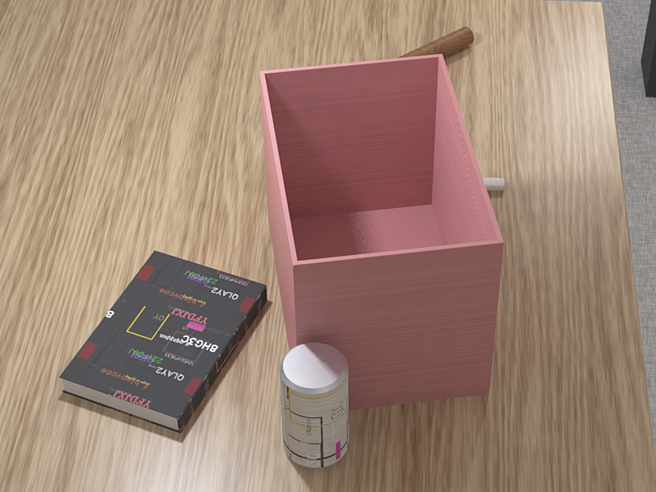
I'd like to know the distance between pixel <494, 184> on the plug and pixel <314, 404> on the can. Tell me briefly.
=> 1.6 ft
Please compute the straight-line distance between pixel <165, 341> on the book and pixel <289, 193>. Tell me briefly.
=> Close to 0.8 ft.
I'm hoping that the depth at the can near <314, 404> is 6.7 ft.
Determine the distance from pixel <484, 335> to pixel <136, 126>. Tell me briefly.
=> It's about 2 ft.
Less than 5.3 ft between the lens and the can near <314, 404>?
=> yes
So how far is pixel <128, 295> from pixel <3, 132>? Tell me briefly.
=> It's about 1.2 ft.
